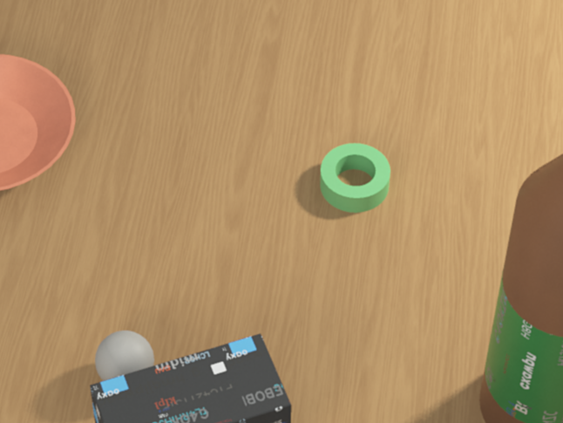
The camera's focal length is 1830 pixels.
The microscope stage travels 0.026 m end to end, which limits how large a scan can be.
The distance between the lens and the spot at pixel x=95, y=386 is 1.2 m.
